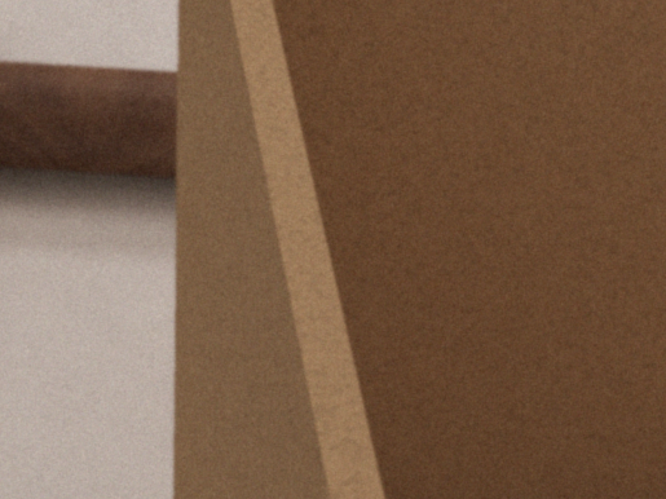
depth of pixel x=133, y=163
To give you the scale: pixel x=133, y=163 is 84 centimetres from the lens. 84 centimetres
